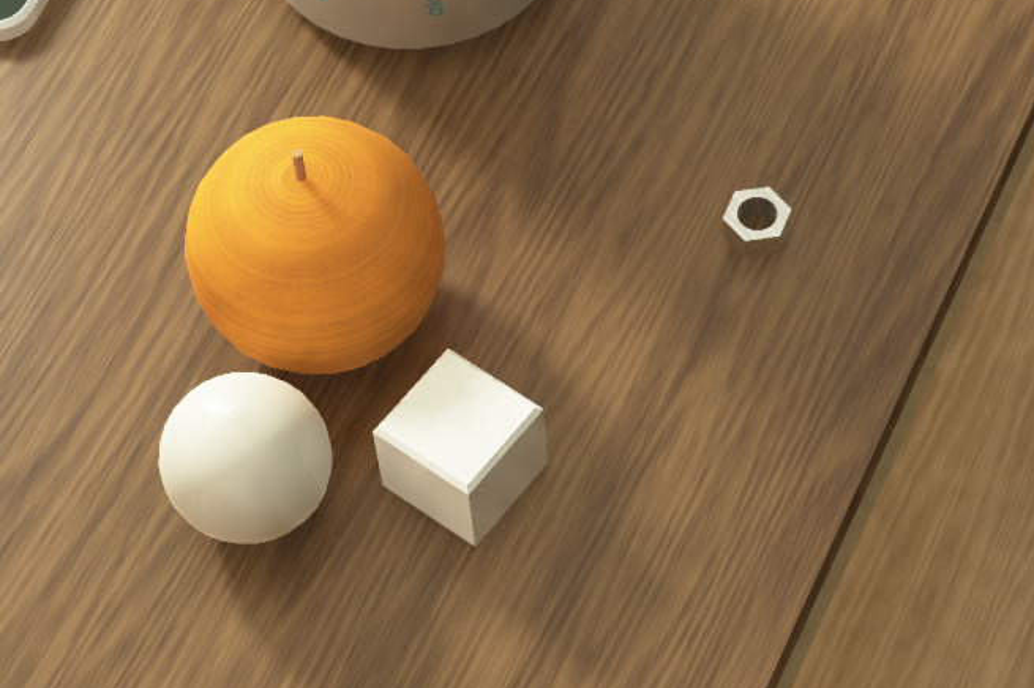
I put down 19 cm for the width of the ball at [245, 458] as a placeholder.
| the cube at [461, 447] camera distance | 69 cm |
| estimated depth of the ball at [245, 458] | 68 cm |
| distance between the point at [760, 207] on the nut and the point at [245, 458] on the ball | 16 cm |
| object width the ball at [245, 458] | 4 cm |
